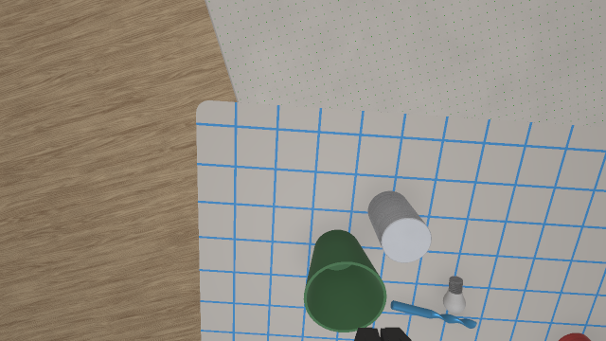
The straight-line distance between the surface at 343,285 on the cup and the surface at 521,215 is 244 millimeters.
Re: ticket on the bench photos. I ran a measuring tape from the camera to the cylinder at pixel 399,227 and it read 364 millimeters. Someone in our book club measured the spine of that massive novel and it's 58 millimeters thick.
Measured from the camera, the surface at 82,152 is 1261 millimeters away.
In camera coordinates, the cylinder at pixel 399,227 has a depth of 364 millimeters.
